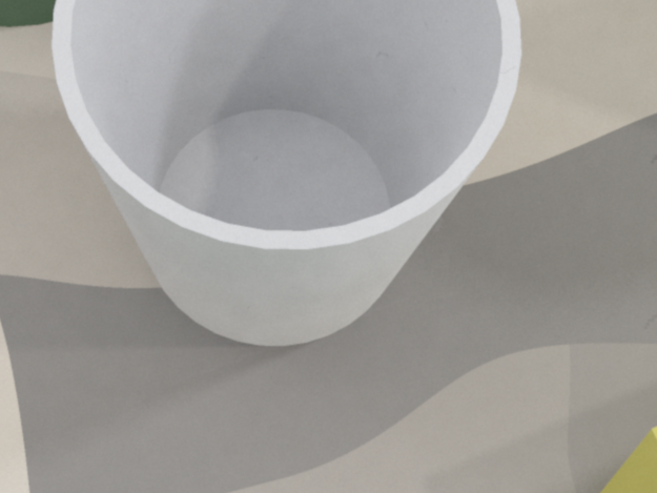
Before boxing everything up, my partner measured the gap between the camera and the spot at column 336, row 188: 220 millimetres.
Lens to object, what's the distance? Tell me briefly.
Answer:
220 millimetres, going by the figure you gave.
